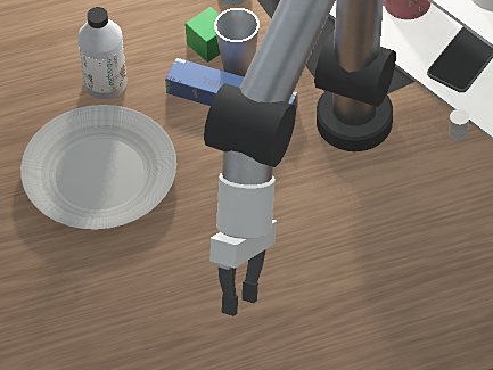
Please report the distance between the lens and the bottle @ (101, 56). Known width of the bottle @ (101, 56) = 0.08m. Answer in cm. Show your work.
True size = 8.0 cm (given)
Endpoints: (79, 55), (123, 50)
Apparent size = sqrt((123 - 79)^2 + (55 - 50)^2) = 44 px
Focal length: about 2200 px
Distance = focal length * true size / apparent size = 2200 * 8.0 / 44 = 400.0 cm
